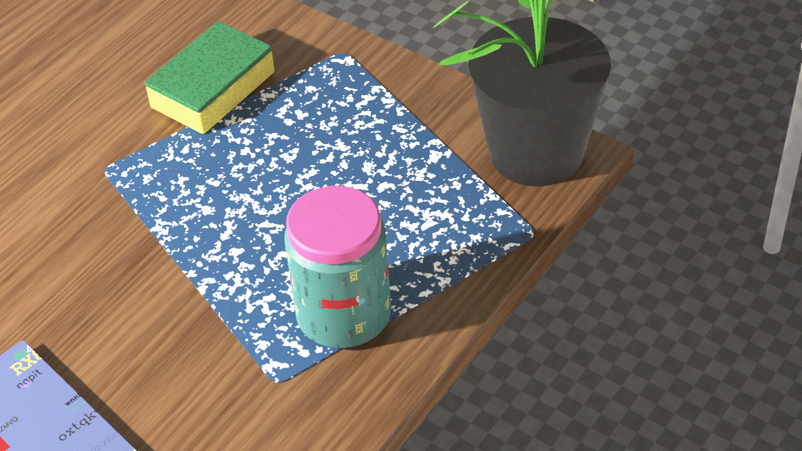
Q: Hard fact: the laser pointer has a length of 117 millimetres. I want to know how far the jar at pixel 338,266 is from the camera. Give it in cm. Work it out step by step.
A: Actual span ≈ 13.8 cm
Edge pixels: (331, 186), (343, 347)
Span in the image = sqrt((343 - 331)^2 + (347 - 186)^2) = 161 px
Focal length ≈ 1480 px
Distance = focal length * actual span / span in the image = 1480 * 13.8 / 161 = 126.9 cm
